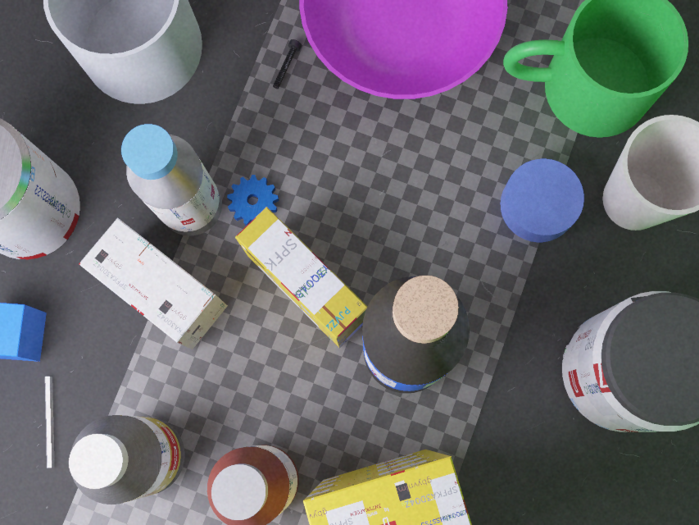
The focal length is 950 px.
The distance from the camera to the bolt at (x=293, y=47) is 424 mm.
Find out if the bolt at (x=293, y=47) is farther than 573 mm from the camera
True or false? false
